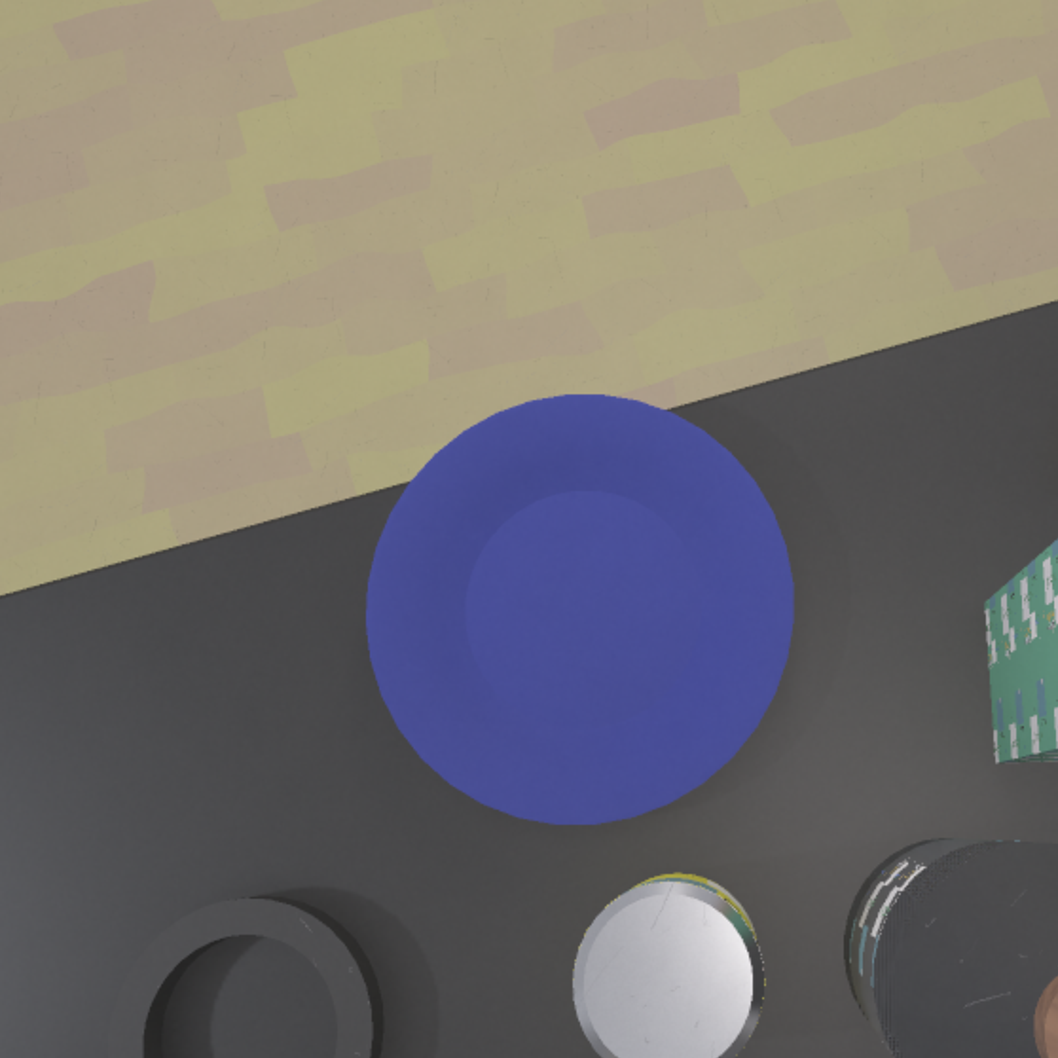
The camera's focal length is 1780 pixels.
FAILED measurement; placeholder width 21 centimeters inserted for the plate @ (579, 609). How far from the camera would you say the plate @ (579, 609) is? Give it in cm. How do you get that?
True size ≈ 17.8 cm
Endpoints: (366, 609), (791, 609)
Size in the image = 791 − 366 = 425 px
Distance = focal length × true size ÷ size in the image = 1780 × 17.8 ÷ 425 = 74.6 cm
